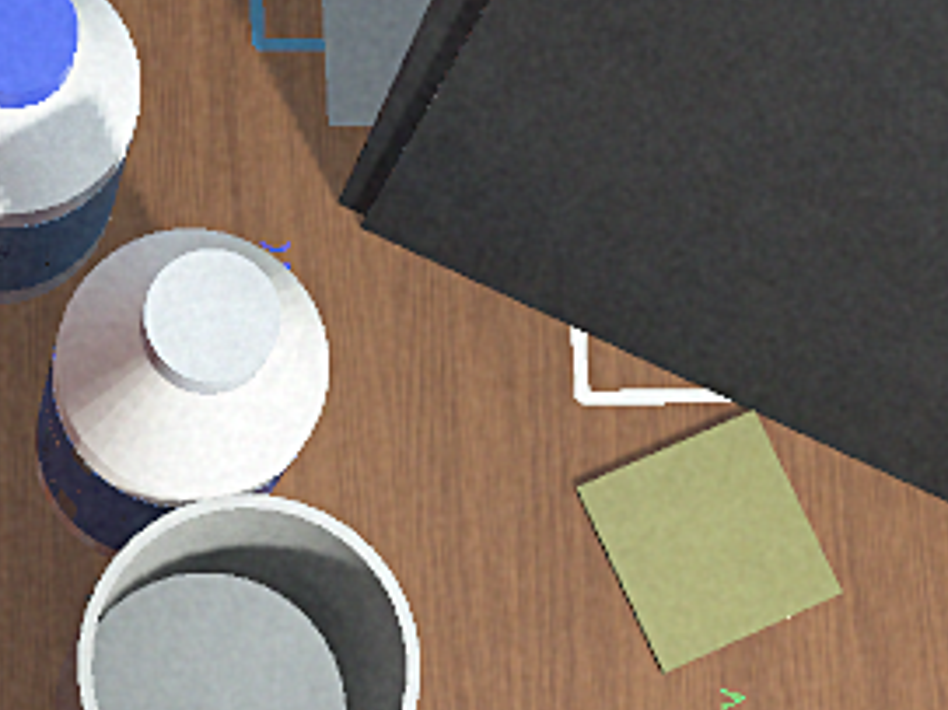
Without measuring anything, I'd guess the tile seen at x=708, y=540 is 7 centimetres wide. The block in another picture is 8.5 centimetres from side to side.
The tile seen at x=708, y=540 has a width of 5.3 centimetres.
